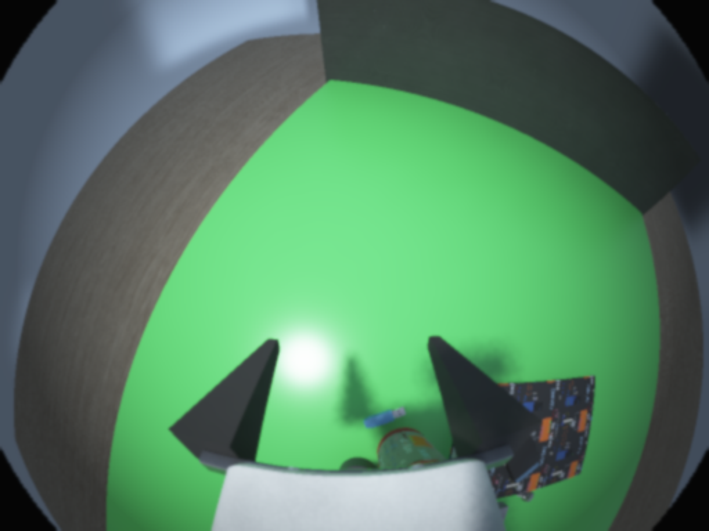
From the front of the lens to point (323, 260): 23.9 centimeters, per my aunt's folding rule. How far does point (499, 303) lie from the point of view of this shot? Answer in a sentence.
The scene depth at point (499, 303) is 21.5 centimeters.
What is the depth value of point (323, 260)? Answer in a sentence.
Seen from the camera, point (323, 260) lies at a depth of 23.9 centimeters.
